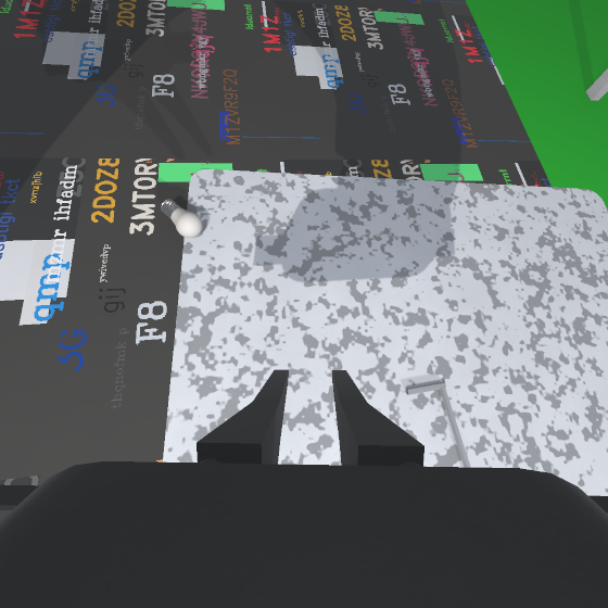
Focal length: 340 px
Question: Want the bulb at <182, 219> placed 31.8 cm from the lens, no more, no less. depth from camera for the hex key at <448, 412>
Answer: Around 23.3 cm.

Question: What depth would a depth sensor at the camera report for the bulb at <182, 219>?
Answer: Around 24.6 cm.

